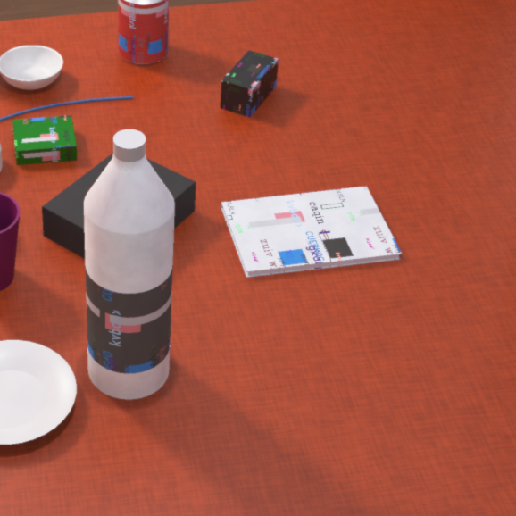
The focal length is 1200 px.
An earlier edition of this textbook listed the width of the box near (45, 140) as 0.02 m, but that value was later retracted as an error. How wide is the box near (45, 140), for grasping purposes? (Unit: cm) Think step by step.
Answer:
Distance ≈ 159.4 cm
Edges: (15, 142), (75, 137)
Size in pixels = √((75 - 15)² + (142 - 137)²) = 60 px
Real size = distance · size in pixels / focal length = 159.4 · 60 / 1200 = 8.0 cm
